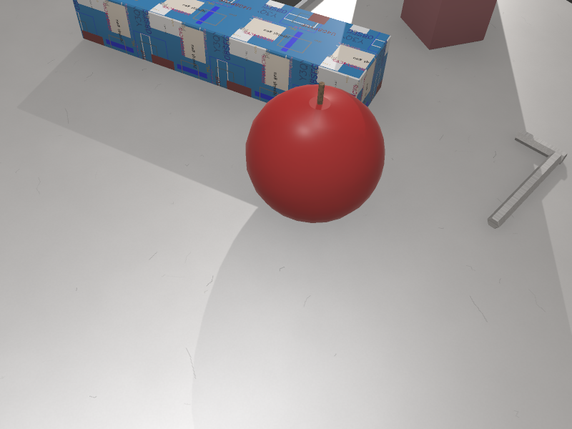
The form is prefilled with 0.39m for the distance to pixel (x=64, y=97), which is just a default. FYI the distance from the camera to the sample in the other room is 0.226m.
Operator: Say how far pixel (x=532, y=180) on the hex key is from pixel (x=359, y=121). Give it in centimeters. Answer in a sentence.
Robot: Between pixel (x=532, y=180) on the hex key and pixel (x=359, y=121), the distance is 11.1 centimetres.
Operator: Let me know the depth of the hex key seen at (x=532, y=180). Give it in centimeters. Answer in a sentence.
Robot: The depth at the hex key seen at (x=532, y=180) is 28.8 centimetres.
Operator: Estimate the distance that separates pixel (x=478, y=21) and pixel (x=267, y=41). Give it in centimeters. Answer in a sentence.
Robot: As the crow flies, pixel (x=478, y=21) to pixel (x=267, y=41) is 15.5 centimetres.
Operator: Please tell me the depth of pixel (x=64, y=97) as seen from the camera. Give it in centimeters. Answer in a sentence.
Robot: Measured from the camera, pixel (x=64, y=97) is 32.9 centimetres away.
